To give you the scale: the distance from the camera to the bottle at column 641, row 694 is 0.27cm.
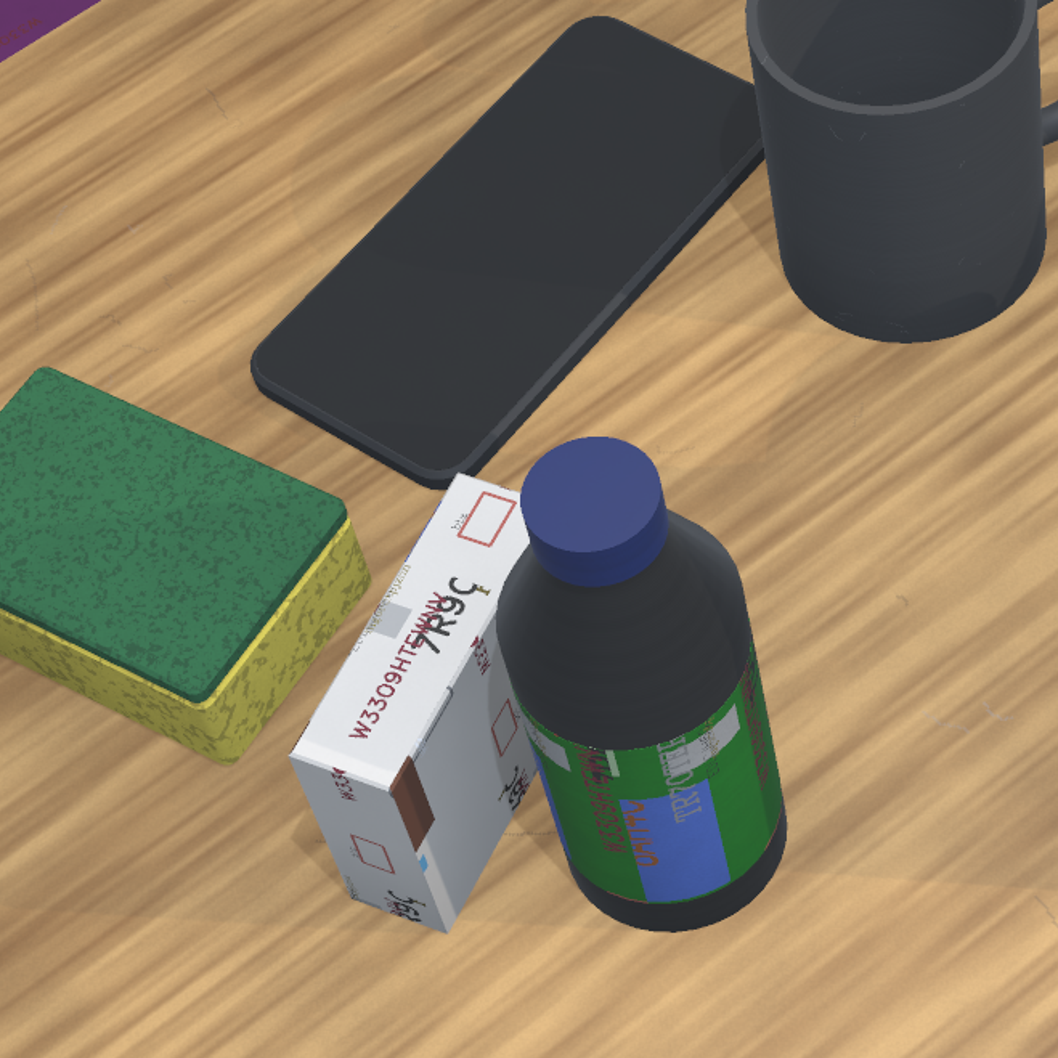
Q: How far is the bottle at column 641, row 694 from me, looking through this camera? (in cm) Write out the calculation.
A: 0.27cm can't be right, so I'll go by the picture.
Real span ≈ 5.4 cm
Endpoints: (523, 718), (753, 648)
Span in the image = sqrt((753 - 523)^2 + (718 - 648)^2) = 240 px
Focal length ≈ 3140 px
Depth = focal length * real span / span in the image = 3140 * 5.4 / 240 = 70.7 cm
